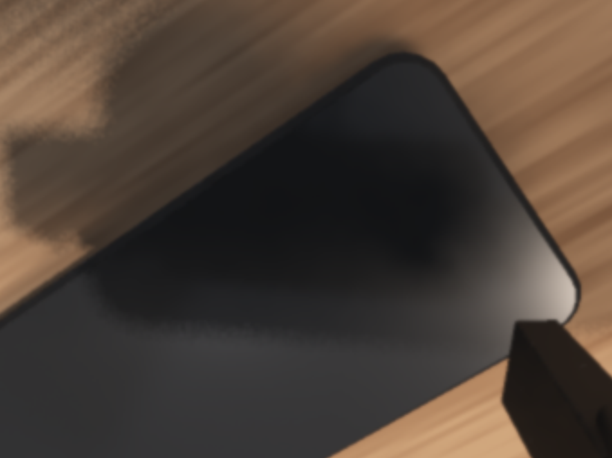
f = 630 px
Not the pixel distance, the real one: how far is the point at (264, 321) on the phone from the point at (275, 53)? roughly 6.2 cm
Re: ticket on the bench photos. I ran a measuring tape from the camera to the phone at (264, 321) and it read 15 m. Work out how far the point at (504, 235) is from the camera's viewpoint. roughly 14.1 cm
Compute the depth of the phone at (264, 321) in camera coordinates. About 15 cm, going by the photo. Is 15 m a typo?
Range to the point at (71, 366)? roughly 15.6 cm
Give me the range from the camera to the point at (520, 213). roughly 13.9 cm
